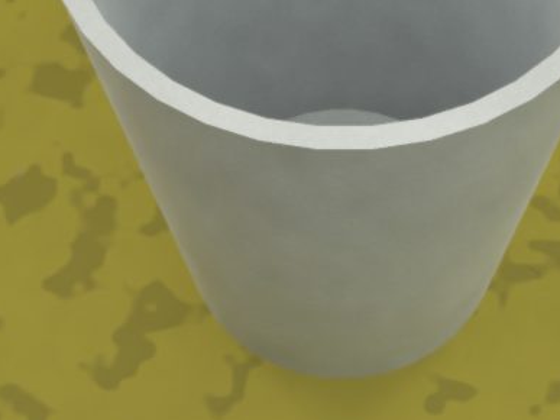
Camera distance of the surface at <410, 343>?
10.3 in
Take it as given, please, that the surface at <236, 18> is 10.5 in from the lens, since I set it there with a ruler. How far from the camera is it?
10.5 in
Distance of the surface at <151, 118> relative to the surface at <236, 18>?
2.7 in
